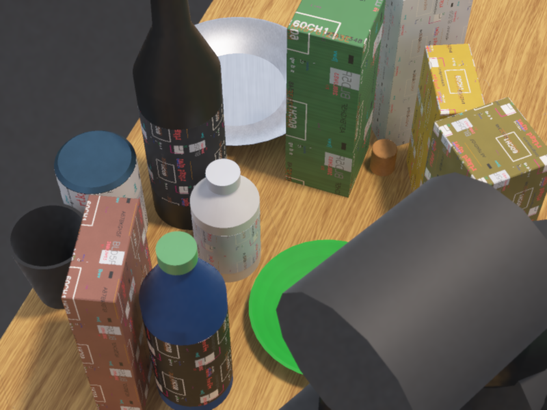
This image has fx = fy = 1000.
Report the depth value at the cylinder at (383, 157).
100.2 centimetres

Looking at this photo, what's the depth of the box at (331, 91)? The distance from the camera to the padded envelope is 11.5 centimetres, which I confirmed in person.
89.6 centimetres

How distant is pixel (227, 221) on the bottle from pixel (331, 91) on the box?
15 centimetres

